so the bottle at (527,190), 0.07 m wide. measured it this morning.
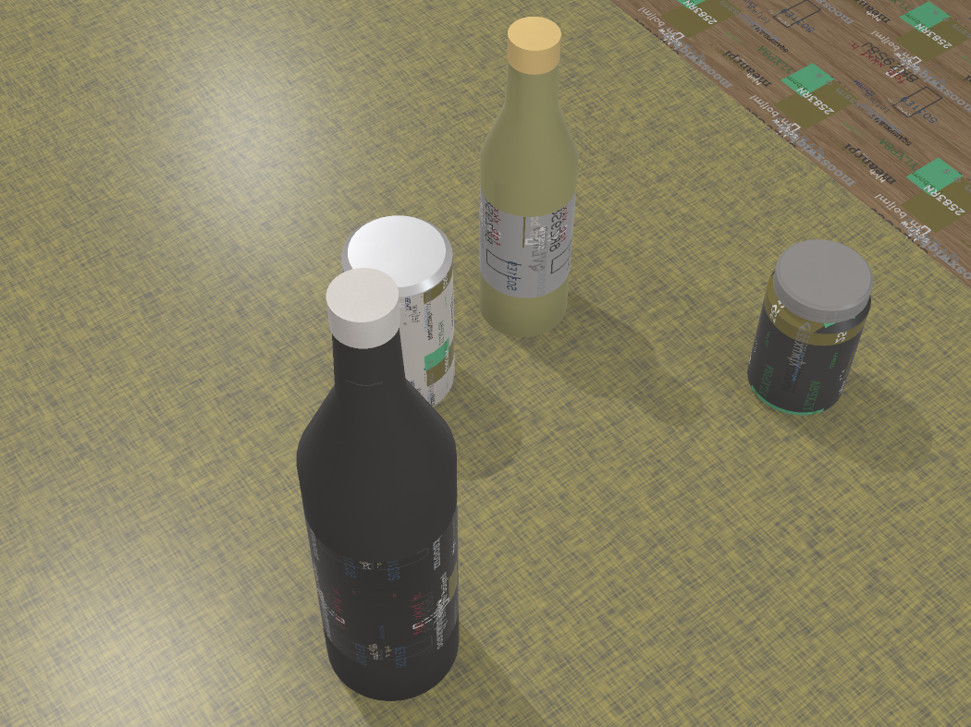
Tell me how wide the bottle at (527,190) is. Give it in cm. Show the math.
True span = 7.0 cm, as given
Answer: 7.0 cm
